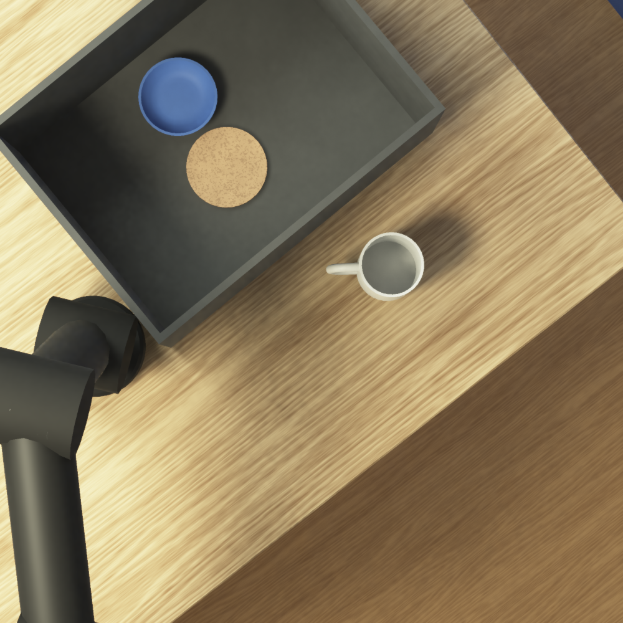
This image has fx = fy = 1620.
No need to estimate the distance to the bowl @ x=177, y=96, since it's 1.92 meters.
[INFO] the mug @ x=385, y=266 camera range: 1.92 meters
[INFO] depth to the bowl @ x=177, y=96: 1.92 meters
